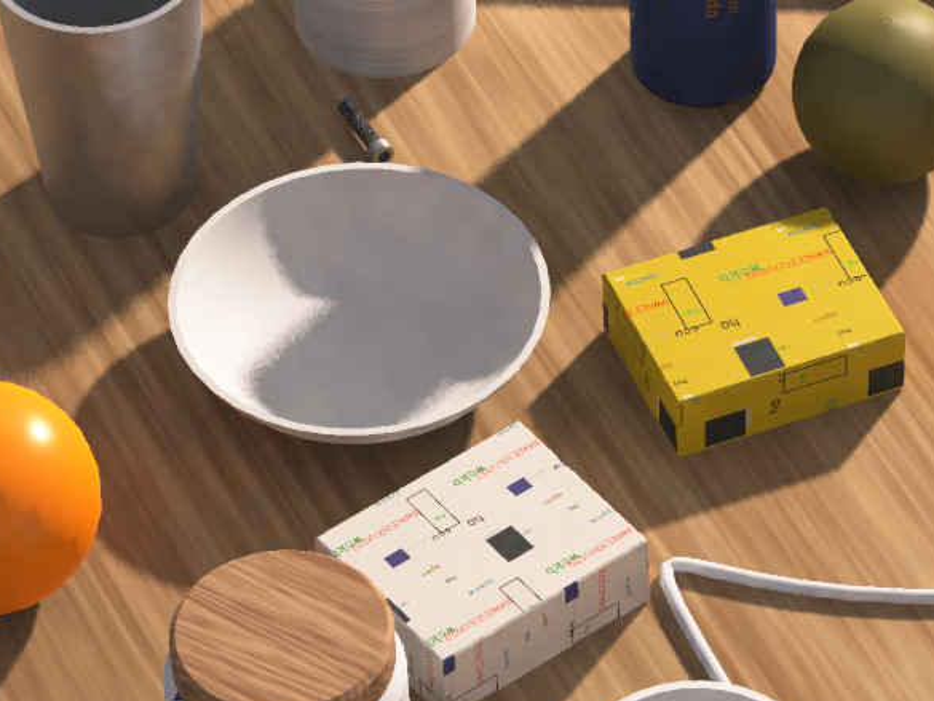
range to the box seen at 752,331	2.04m.
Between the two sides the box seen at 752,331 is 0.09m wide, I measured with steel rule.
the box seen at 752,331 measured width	0.09m.
